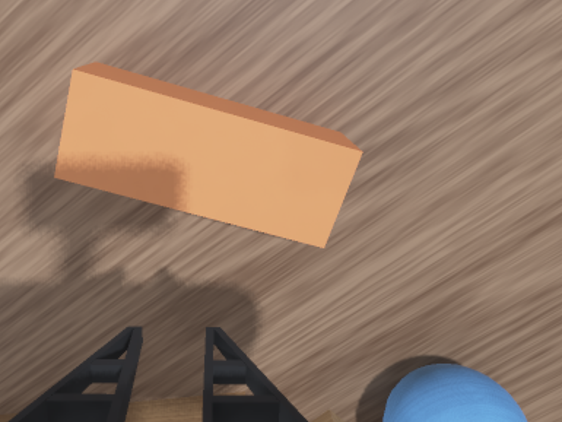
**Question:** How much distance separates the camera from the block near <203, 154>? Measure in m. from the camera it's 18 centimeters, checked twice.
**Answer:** 0.18 metres, as you mentioned.

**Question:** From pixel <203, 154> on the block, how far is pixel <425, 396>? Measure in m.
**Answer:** 0.155 metres

